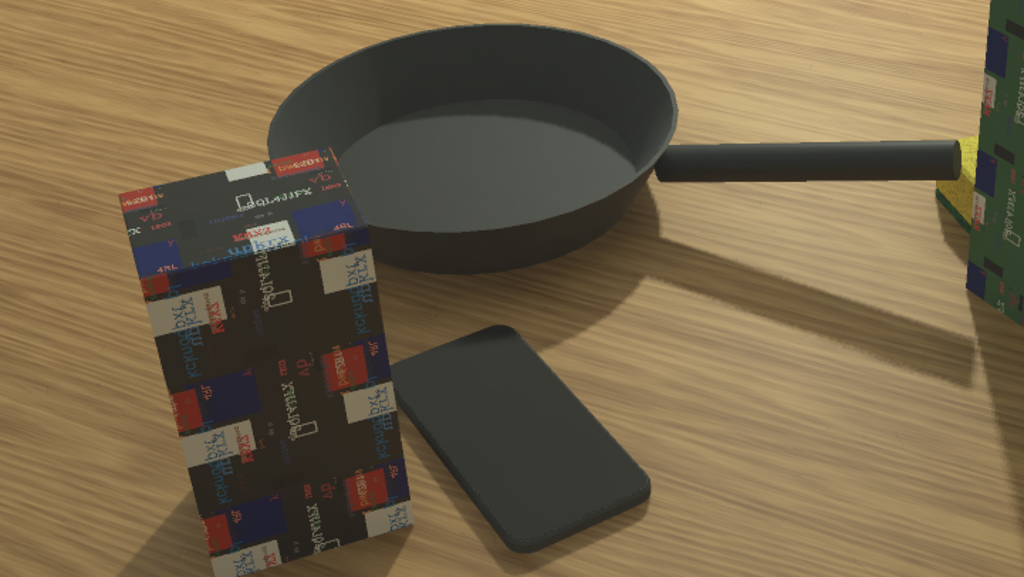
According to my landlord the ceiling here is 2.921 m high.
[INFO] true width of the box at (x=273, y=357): 0.089 m.
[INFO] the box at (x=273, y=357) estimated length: 0.177 m.
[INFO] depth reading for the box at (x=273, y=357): 0.689 m.
